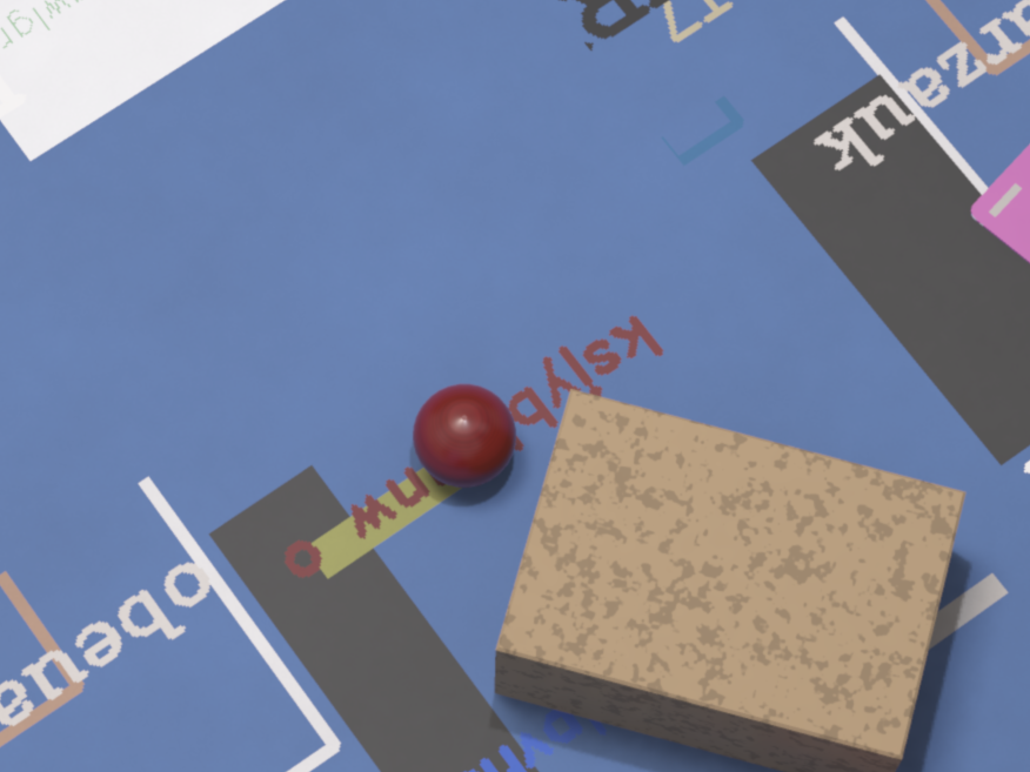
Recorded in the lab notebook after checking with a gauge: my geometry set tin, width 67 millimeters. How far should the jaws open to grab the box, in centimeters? 10.4 cm
